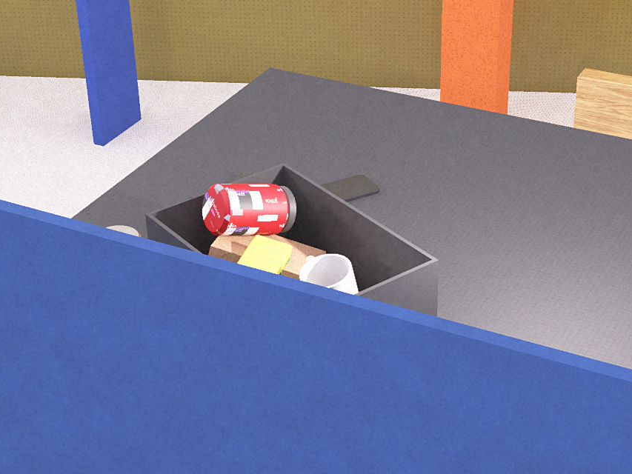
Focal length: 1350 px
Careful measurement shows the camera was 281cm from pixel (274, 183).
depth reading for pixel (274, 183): 281cm.
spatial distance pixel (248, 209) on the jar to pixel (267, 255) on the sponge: 11cm.
